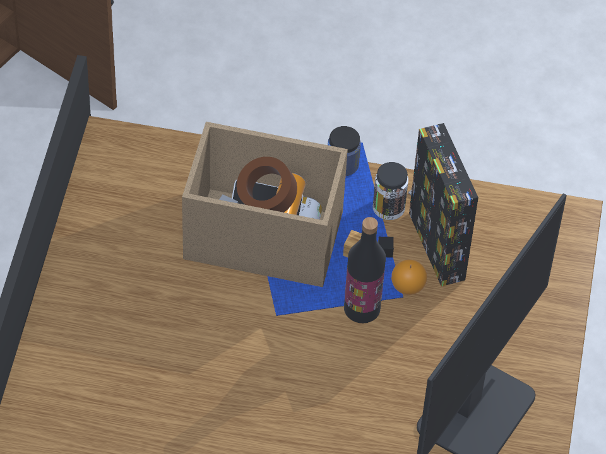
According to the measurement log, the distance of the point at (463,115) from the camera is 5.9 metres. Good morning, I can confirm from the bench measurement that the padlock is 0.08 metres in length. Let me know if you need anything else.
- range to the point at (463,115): 5.9 metres
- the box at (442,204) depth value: 4.6 metres
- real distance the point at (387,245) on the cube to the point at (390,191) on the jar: 0.11 metres
